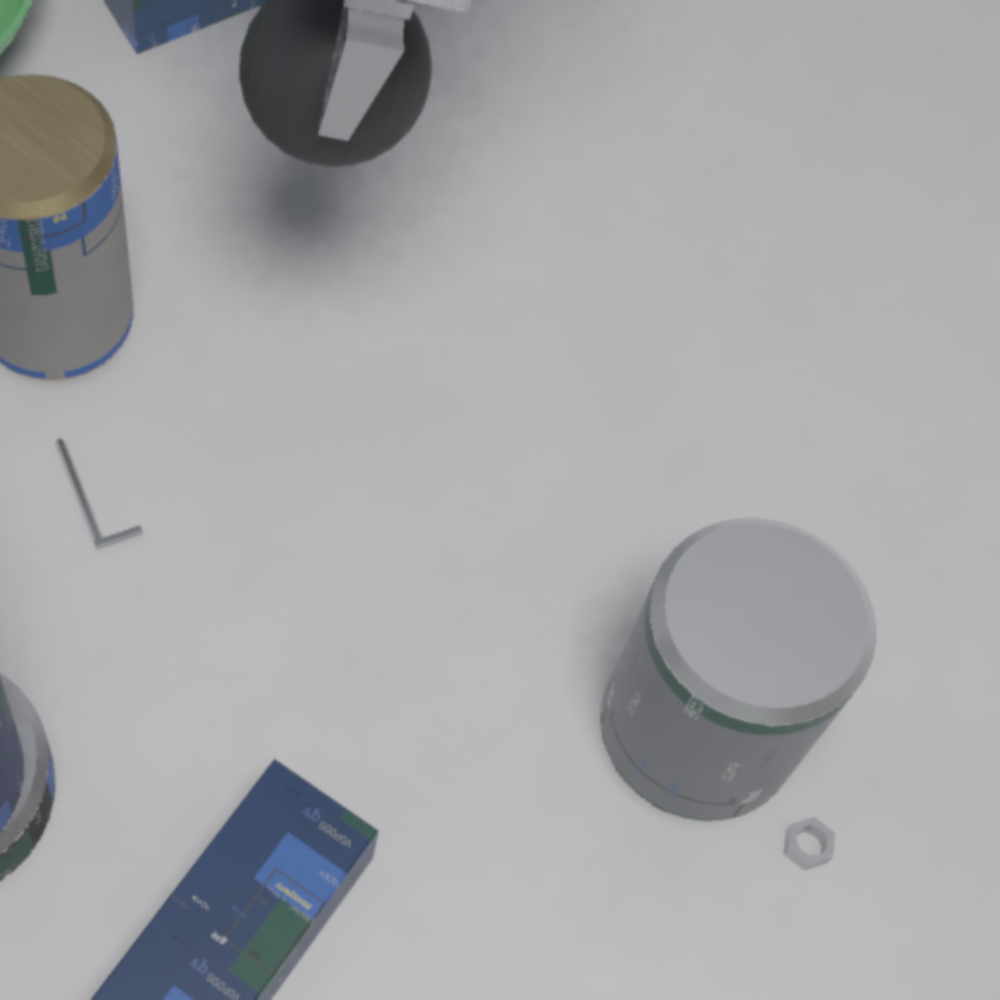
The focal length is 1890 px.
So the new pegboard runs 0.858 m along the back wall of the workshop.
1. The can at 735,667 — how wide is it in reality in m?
about 0.069 m
